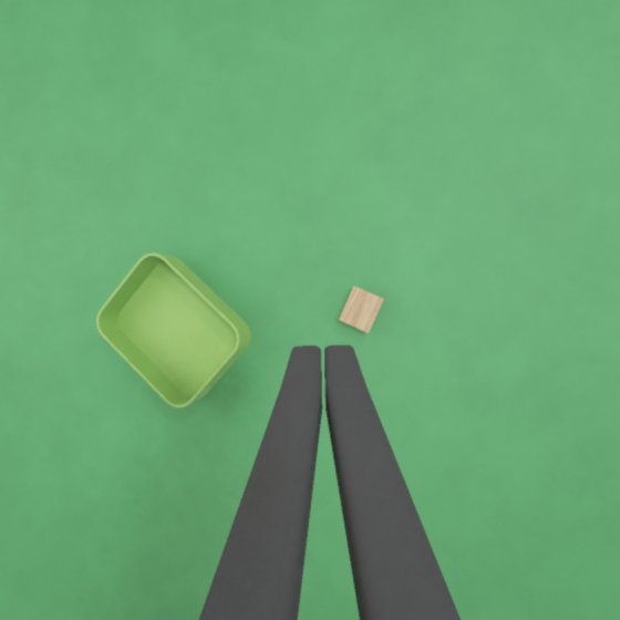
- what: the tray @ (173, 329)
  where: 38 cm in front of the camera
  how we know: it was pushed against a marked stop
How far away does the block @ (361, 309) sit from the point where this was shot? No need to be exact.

Around 33 cm.

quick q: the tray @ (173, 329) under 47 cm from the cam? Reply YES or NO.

YES.

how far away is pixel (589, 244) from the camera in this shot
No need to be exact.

Around 31 cm.

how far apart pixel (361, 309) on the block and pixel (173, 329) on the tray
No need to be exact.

Around 19 cm.

